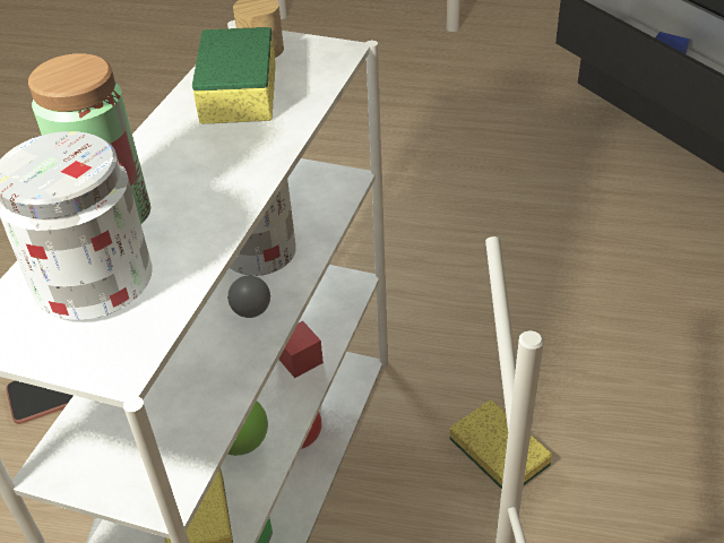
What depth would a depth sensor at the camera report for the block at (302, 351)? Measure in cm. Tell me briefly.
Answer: It's about 99.3cm away.
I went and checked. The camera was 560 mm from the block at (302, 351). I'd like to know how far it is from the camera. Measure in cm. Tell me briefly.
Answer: It's 56cm, as stated.
